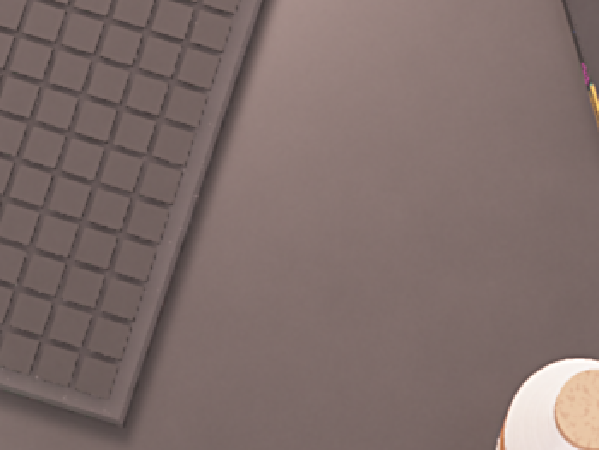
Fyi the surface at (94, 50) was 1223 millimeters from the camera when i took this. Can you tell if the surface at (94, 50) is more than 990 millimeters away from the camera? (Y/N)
Y.
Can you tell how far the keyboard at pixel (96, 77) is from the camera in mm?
Approx. 1220 millimeters.
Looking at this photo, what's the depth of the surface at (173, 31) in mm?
Approx. 1223 millimeters.
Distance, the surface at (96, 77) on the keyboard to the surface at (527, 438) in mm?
Approx. 301 millimeters.
